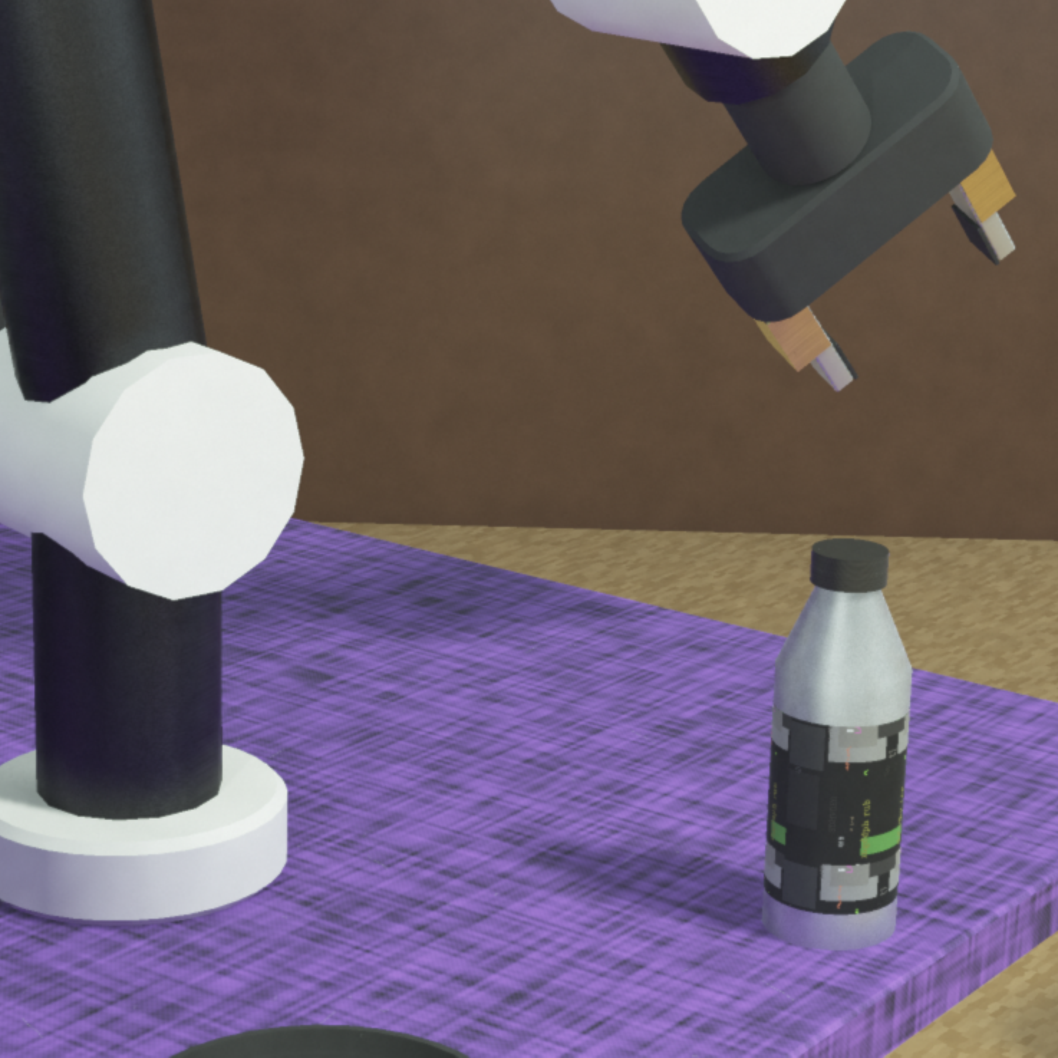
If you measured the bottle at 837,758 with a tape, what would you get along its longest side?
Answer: 162 millimetres
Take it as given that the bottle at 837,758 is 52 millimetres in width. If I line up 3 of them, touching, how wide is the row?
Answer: 156 millimetres
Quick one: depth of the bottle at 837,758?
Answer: 1086 millimetres
